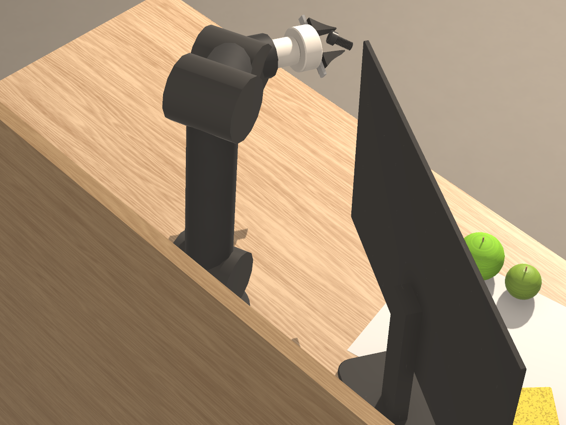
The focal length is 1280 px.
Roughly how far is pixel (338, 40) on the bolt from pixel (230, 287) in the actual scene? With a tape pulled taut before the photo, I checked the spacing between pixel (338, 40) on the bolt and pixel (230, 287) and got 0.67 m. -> 0.67 m.
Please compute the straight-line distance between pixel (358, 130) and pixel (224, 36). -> 0.4 m.
